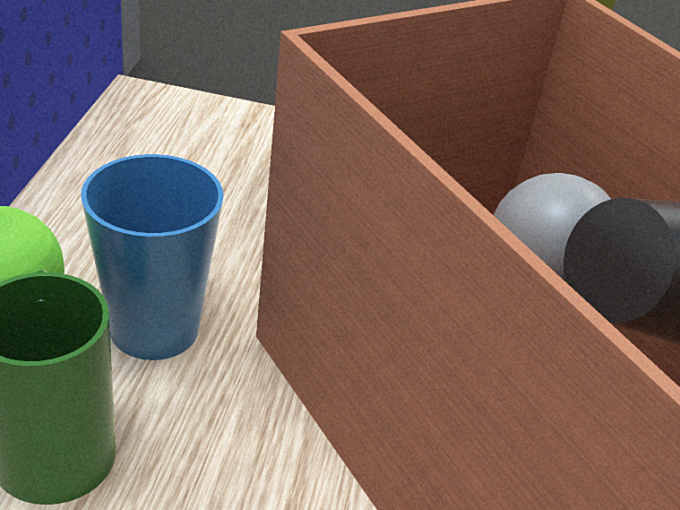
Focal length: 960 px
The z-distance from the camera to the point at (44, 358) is 535 millimetres.
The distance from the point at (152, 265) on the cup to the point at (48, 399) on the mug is 110 millimetres.
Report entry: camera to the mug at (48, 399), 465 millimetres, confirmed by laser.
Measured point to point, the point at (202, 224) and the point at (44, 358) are 116 millimetres apart.
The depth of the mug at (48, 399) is 465 millimetres.
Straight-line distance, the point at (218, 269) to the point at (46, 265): 136 millimetres.
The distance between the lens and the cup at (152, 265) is 546 millimetres.
